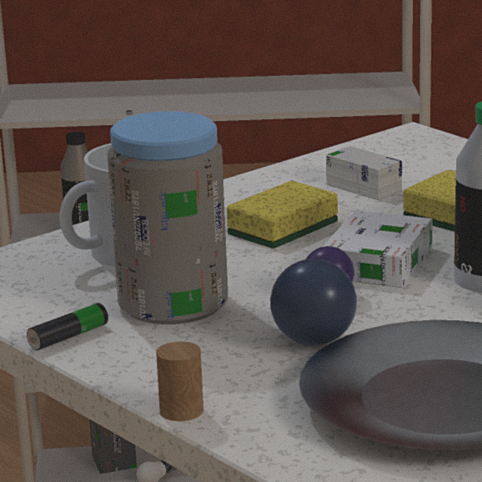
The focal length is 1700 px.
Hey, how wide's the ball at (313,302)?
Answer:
approximately 0.06 m
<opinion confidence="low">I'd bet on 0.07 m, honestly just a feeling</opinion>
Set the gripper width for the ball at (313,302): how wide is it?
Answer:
approximately 0.06 m
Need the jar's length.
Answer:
approximately 0.17 m
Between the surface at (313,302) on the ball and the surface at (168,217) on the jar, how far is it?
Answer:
approximately 0.13 m
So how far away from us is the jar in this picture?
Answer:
approximately 1.3 m
